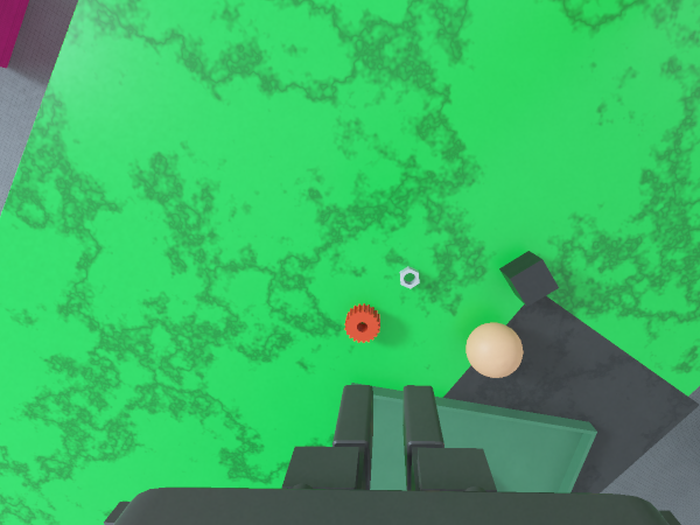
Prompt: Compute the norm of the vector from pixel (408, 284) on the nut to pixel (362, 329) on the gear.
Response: 70 millimetres

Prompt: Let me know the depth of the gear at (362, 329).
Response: 401 millimetres

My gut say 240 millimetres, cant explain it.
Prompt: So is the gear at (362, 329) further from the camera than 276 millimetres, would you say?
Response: Yes

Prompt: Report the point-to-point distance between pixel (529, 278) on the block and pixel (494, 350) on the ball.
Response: 78 millimetres

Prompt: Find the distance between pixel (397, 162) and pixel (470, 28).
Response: 129 millimetres

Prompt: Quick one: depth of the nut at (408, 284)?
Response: 390 millimetres

